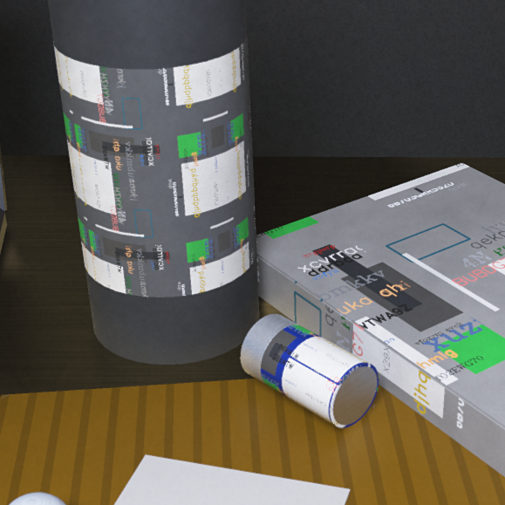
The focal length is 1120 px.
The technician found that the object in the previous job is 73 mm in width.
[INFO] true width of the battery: 32 mm
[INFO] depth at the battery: 515 mm
